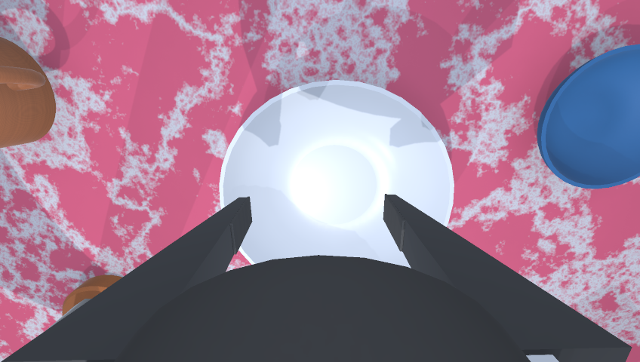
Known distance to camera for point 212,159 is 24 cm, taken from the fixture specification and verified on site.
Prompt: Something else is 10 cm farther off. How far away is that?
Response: 34 cm

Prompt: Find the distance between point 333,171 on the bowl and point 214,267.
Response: 14.5 cm

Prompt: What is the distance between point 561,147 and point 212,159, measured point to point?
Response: 29.2 cm

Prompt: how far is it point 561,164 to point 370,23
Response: 18.8 cm

